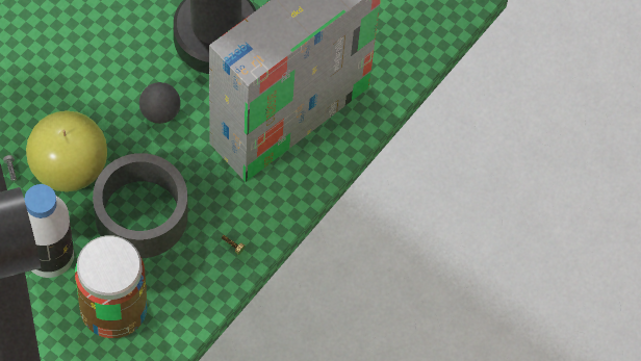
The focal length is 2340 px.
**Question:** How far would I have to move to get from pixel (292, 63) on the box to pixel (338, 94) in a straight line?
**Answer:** 0.17 m

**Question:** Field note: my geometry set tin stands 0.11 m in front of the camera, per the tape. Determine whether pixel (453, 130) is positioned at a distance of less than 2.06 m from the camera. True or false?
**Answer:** False

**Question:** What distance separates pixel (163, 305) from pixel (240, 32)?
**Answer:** 0.3 m

